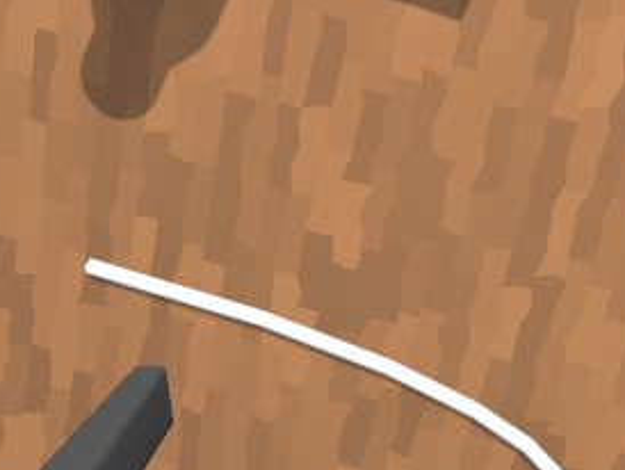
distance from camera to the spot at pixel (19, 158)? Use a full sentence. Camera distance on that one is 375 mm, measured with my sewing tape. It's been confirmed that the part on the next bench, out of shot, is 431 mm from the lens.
The spot at pixel (19, 158) is at a depth of 375 mm.
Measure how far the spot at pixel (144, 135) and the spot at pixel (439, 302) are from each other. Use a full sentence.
The spot at pixel (144, 135) and the spot at pixel (439, 302) are 153 mm apart.
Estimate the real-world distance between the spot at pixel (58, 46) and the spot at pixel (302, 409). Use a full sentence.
The vector from the spot at pixel (58, 46) to the spot at pixel (302, 409) has a length of 200 mm.
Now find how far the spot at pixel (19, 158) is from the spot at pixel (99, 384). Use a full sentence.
The vector from the spot at pixel (99, 384) to the spot at pixel (19, 158) has a length of 116 mm.
